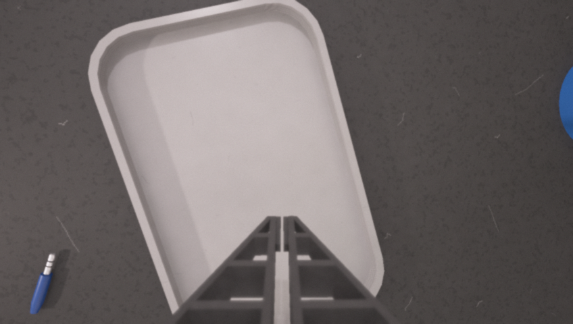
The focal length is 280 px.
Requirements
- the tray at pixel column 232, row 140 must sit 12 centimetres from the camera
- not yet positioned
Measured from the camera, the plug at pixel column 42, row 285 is 18 centimetres away.
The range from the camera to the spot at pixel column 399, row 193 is 24 centimetres.
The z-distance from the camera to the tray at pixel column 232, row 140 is 21 centimetres.
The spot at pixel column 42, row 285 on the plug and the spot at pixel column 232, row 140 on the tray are 16 centimetres apart.
